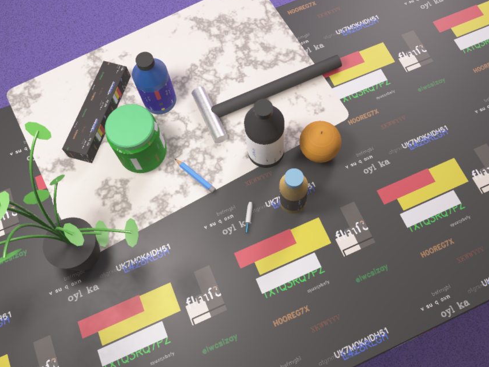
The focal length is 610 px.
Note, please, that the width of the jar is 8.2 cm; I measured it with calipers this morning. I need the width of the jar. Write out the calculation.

Actual span = 8.2 cm (from the question)
Answer: 8.2 cm
